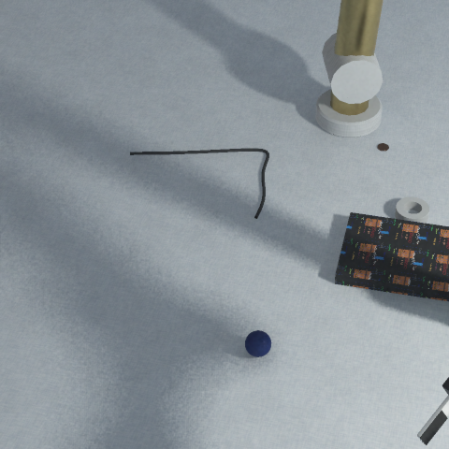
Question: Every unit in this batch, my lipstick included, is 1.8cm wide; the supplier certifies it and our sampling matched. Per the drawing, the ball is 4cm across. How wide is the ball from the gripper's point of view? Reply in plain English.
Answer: 4cm

